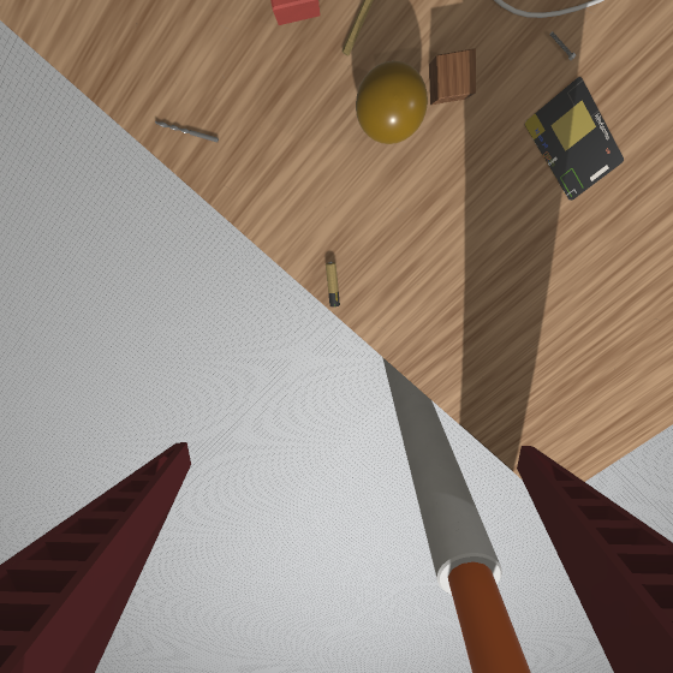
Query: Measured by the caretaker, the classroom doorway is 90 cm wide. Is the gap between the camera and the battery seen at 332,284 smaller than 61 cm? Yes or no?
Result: yes
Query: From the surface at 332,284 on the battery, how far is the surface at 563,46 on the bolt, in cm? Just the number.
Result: 27.2
